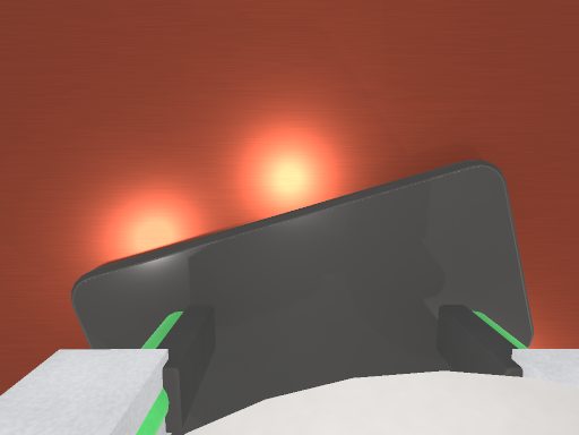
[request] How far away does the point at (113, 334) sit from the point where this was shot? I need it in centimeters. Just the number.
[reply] 11.4
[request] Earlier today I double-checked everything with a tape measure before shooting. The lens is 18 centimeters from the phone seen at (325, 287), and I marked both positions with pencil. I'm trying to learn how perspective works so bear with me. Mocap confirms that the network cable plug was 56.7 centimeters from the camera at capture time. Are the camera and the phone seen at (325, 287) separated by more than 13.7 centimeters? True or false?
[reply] True
